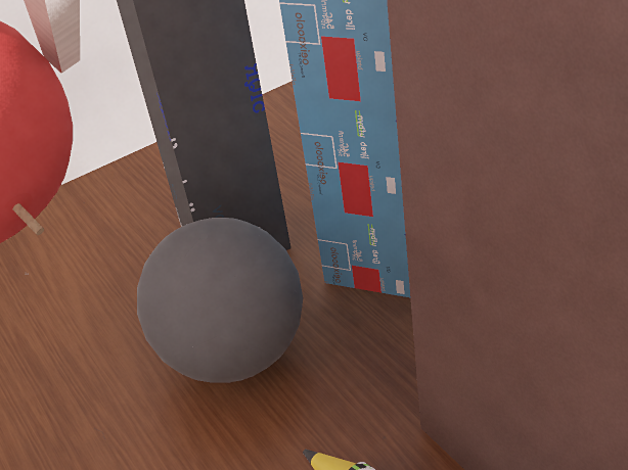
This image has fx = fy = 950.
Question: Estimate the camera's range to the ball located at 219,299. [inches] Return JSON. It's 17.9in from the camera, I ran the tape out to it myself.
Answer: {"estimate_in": 17.9}

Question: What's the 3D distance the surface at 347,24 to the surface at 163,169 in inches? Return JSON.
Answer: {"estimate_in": 10.6}

